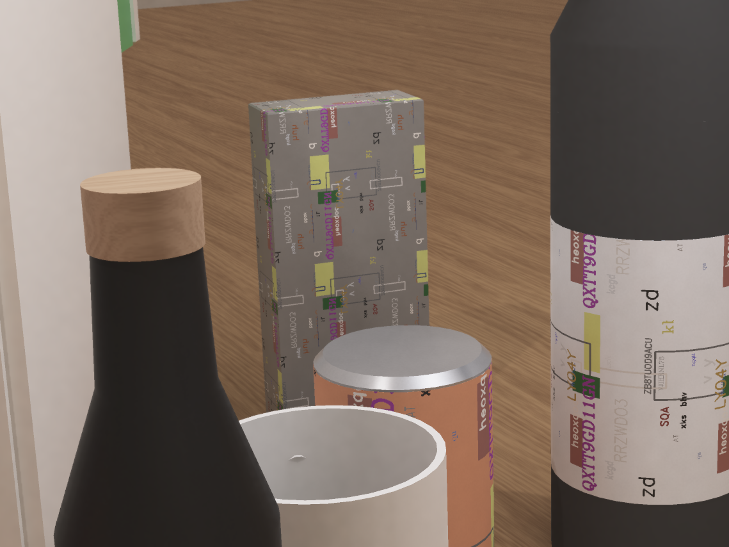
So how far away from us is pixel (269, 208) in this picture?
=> ~762 millimeters.
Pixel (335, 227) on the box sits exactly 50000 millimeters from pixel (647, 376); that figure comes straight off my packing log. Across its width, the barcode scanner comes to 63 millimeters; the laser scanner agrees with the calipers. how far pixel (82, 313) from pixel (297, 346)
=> ~194 millimeters.
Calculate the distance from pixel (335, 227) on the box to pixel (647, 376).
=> Roughly 221 millimeters. The 50000 millimeters figure must have the wrong number or unit.
